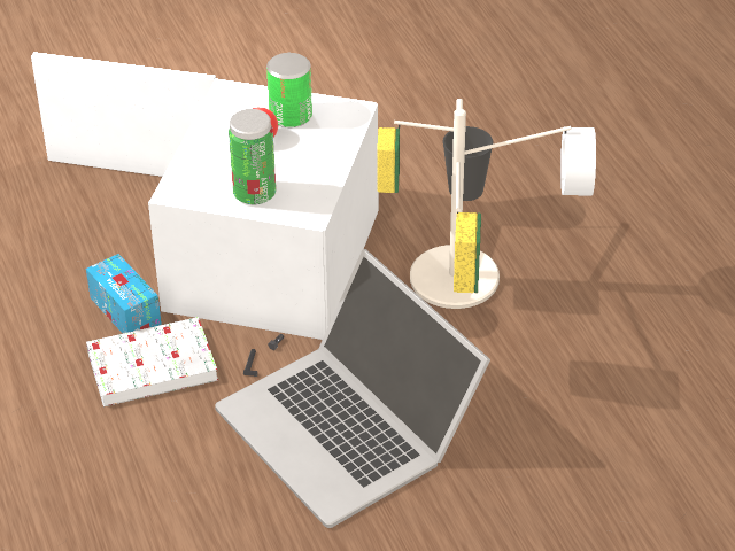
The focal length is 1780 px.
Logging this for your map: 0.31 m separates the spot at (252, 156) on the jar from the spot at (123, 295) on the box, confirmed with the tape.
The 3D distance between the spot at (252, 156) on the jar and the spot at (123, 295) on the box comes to 0.31 m.
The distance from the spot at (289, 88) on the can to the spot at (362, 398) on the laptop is 0.46 m.
